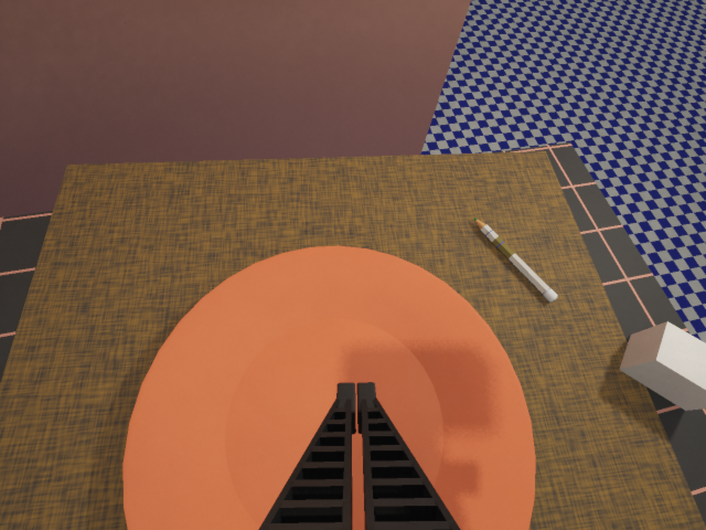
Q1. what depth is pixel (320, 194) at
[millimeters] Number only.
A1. 331

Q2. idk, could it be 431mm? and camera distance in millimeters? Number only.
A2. 331

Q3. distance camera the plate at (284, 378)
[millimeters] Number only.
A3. 256

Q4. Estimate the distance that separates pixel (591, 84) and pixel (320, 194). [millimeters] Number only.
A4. 2040

